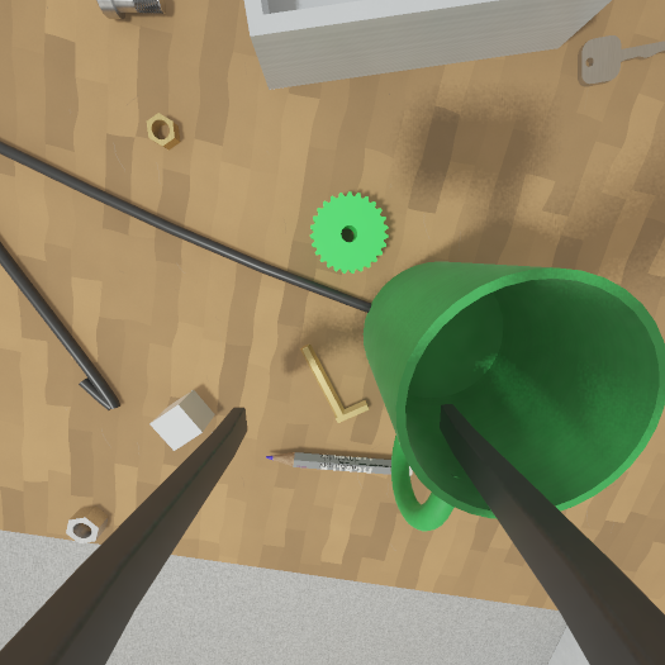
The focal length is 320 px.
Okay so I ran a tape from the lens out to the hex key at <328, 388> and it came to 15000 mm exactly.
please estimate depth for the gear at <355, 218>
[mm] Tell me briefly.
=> Roughly 158 mm.
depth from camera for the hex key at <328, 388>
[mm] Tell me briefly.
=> 15000 mm can't be right. It looks like about 194 mm.
